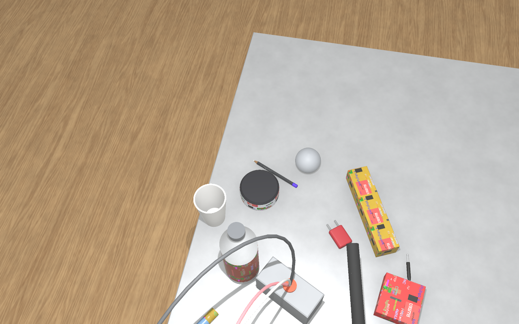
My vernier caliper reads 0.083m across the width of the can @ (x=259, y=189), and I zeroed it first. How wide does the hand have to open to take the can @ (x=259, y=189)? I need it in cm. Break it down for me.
Actual span = 8.3 cm (your figure)
There's nothing to calculate: the width is 8.3 cm.
